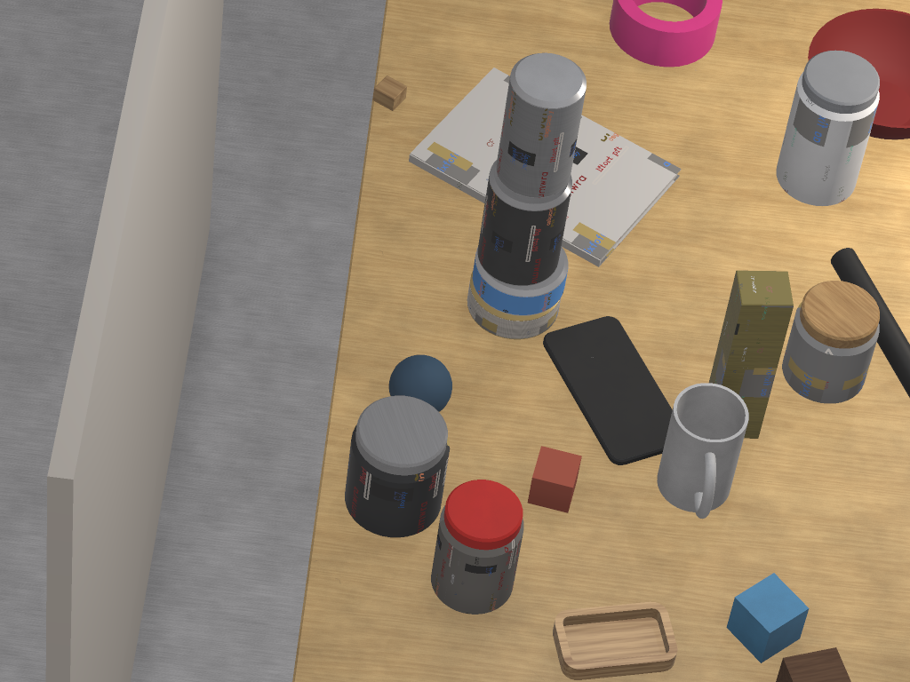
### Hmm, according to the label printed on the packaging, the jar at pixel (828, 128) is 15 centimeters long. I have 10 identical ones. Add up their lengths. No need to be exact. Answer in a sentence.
That would be 150 centimeters.

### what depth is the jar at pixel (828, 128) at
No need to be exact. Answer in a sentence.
It's 305 centimeters away.

